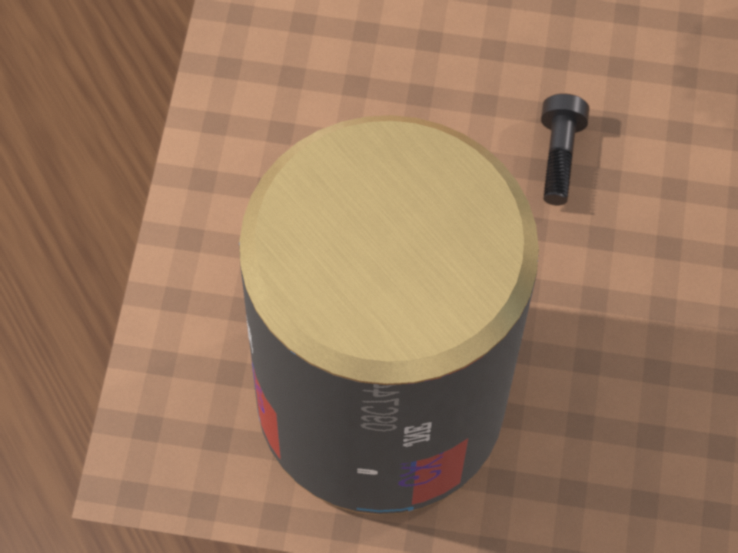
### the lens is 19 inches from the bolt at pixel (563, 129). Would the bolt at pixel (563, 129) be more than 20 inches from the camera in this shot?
no

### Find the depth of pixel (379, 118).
15 inches

